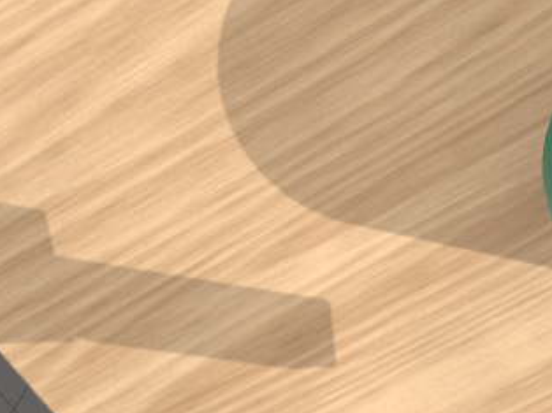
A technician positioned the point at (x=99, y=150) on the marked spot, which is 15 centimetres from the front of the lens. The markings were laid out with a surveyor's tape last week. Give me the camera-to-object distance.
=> 15 centimetres.
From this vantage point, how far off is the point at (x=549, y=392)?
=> 15.8 centimetres from the camera.
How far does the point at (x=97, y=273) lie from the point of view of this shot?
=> 16 centimetres from the camera.
